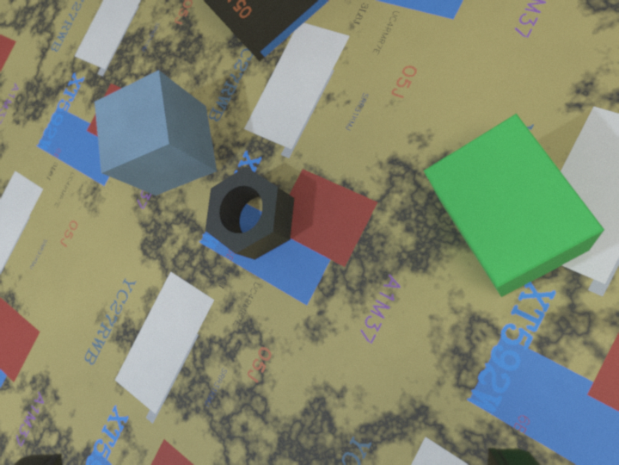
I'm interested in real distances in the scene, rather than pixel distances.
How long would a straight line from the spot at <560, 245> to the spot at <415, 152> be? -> 8.9 cm
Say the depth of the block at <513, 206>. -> 17.7 cm
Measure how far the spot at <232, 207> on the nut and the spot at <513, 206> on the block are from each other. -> 14.1 cm
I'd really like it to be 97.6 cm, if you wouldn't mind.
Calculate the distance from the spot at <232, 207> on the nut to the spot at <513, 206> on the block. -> 14.1 cm
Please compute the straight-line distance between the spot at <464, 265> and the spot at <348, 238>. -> 5.6 cm
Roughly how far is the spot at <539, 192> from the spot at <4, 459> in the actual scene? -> 32.7 cm
